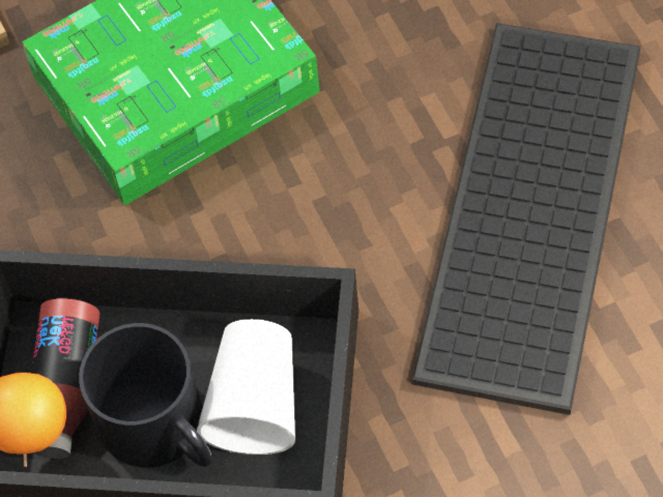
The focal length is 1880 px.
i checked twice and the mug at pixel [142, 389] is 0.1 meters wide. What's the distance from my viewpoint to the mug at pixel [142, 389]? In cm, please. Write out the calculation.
Physical span ≈ 10.0 cm (your figure)
Opposite edges: (91, 416), (196, 387)
Apparent span = √((196 − 91)² + (416 − 387)²) = 109 px
Distance from the camera = focal length × physical span / apparent span = 1880 × 10.0 / 109 = 172.5 cm
